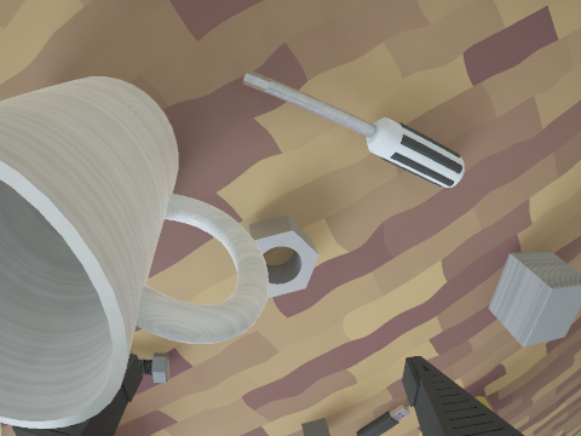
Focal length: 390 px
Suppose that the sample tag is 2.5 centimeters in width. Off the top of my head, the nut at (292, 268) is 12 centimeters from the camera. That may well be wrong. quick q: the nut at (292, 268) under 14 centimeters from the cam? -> No.
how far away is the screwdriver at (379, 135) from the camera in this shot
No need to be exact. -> 16 centimeters.
